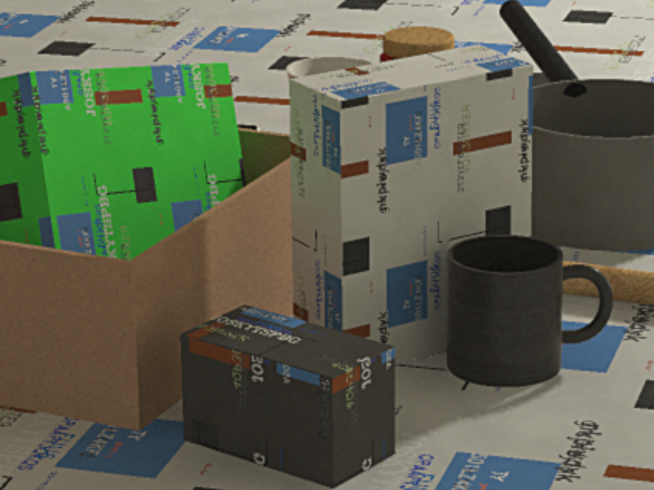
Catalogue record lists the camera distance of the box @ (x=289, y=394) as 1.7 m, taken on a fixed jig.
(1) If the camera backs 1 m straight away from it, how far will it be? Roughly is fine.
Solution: 2.7 m
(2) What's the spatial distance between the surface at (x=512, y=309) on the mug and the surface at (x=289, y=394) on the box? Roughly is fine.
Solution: about 0.2 m
